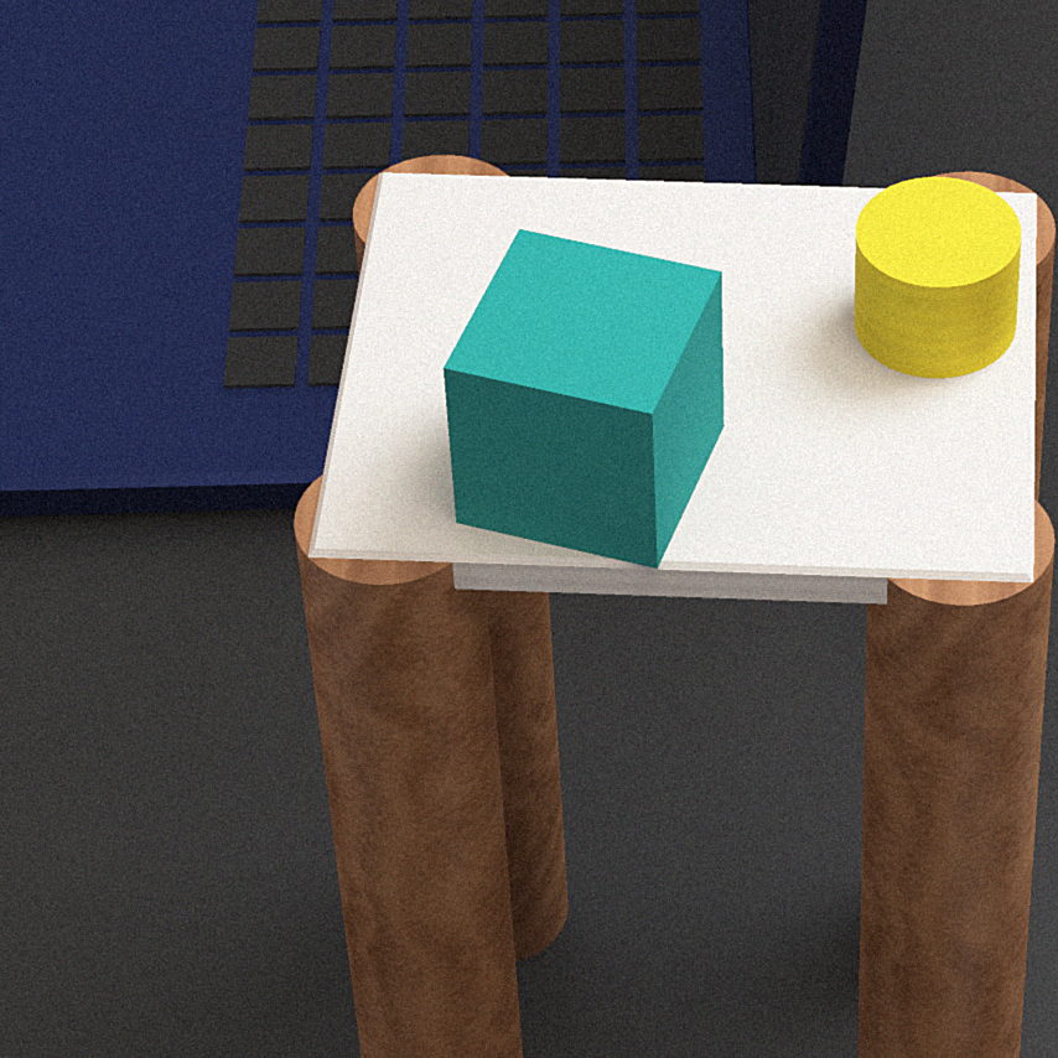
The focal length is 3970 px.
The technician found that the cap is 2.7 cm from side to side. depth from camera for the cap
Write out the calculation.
Actual size ~ 2.7 cm, as given
Endpoints: (856, 276), (1019, 279)
Apparent size = sqrt((1019 - 856)**2 + (279 - 276)**2) = 163 px
Distance from the camera = focal length * actual size / apparent size = 3970 * 2.7 / 163 = 65.8 cm
